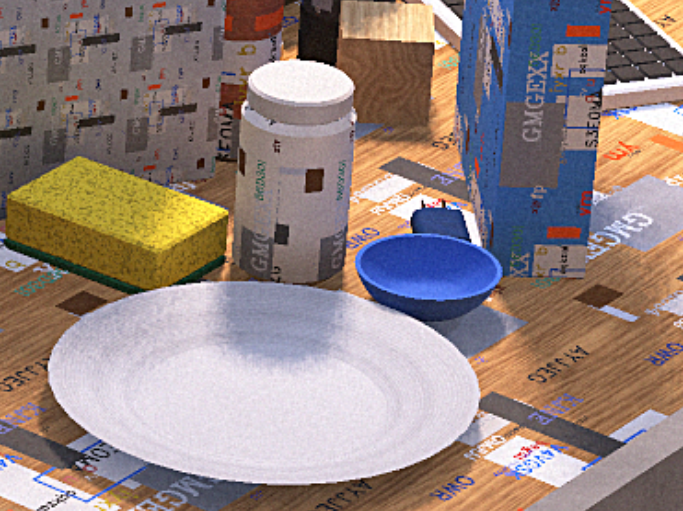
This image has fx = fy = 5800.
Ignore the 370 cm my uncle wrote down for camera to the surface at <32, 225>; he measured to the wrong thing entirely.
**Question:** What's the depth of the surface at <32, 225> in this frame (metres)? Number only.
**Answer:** 3.36

